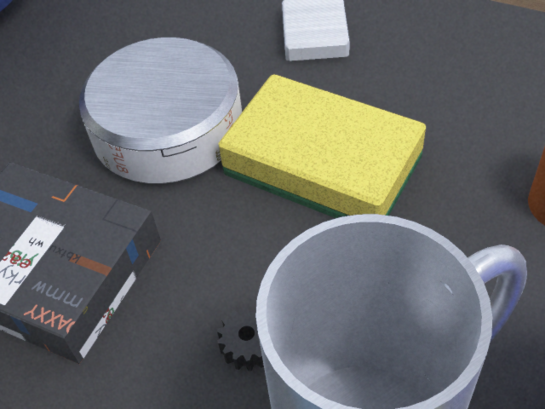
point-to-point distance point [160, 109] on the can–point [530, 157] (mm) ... 196
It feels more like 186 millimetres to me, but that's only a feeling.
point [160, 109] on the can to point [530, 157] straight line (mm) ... 196
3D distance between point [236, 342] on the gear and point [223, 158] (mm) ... 104
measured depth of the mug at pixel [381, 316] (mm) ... 285
